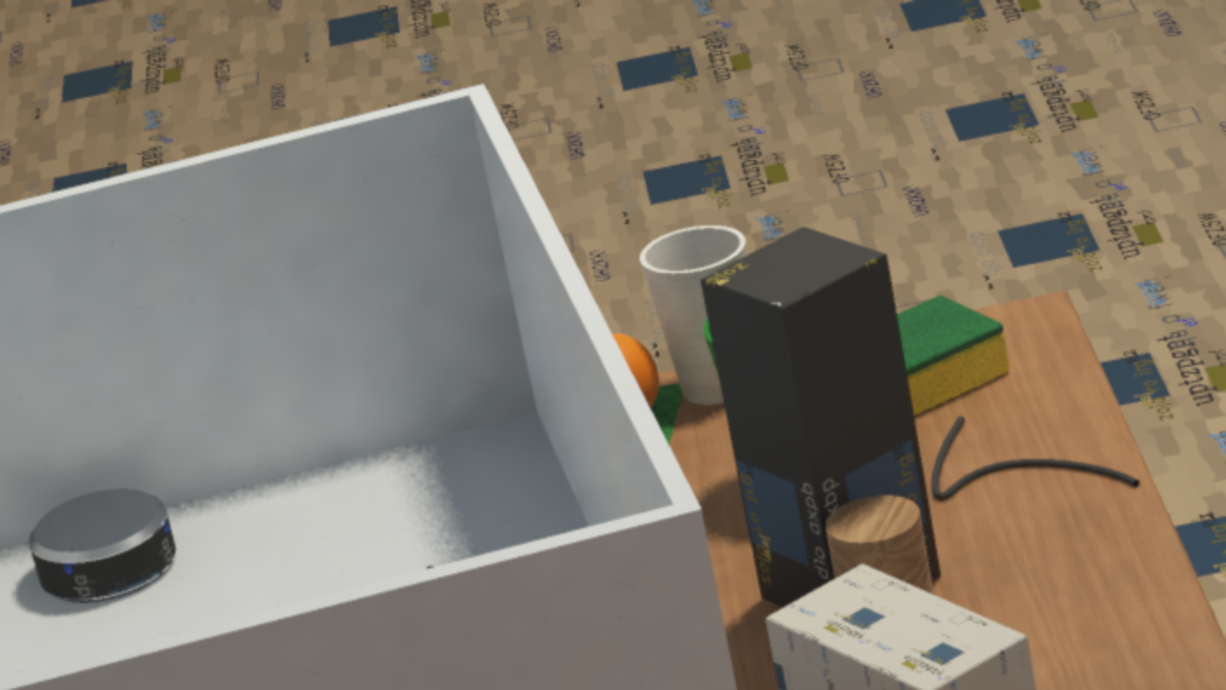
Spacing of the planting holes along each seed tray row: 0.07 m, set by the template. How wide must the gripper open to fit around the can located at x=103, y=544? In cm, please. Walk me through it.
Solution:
Distance ≈ 244.3 cm
Edge pixels: (36, 564), (170, 526)
Span in the image = sqrt((170 - 36)^2 + (564 - 526)^2) = 139 px
Focal length ≈ 4090 px
Actual span = distance * span in the image / focal length = 244.3 * 139 / 4090 = 8.3 cm
